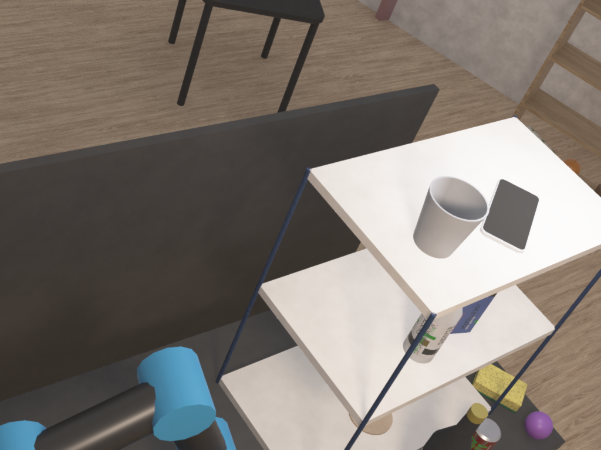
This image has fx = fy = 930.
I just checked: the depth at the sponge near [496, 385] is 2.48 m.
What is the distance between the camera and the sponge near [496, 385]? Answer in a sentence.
It's 2.48 m away.
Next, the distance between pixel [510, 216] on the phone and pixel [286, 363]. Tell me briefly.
Straight line: 0.75 m.
